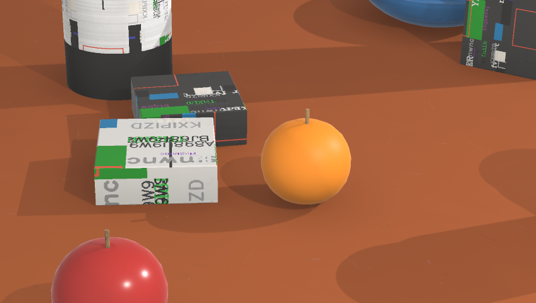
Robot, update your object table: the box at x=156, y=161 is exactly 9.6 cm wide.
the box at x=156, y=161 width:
9.6 cm
